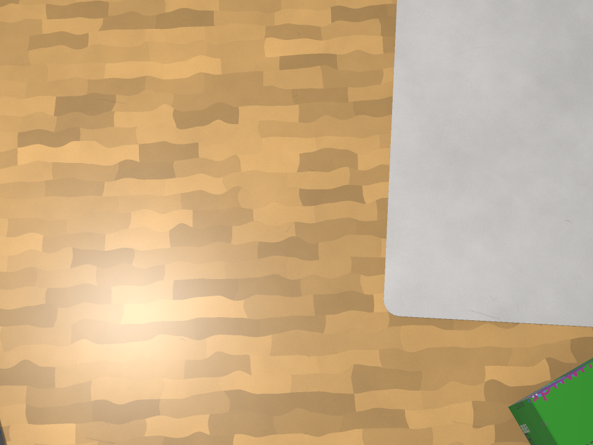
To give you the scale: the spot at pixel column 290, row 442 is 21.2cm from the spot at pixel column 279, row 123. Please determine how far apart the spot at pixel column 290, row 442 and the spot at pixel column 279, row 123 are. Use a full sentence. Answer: In the real scene, the spot at pixel column 290, row 442 and the spot at pixel column 279, row 123 are separated by 21.2cm, point to point.
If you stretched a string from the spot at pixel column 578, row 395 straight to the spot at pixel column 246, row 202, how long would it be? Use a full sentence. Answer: As the crow flies, the spot at pixel column 578, row 395 to the spot at pixel column 246, row 202 is 24.4cm.
